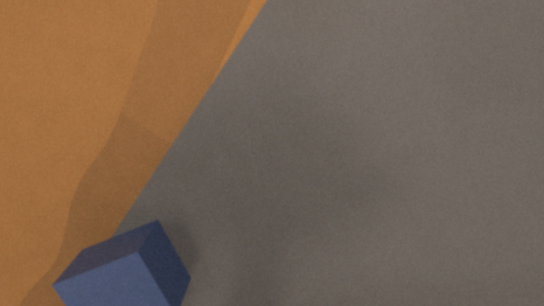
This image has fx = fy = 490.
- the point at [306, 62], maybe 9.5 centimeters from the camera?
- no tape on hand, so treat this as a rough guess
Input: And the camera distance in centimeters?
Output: 11.3 centimeters
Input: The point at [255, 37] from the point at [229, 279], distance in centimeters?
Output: 6.4 centimeters
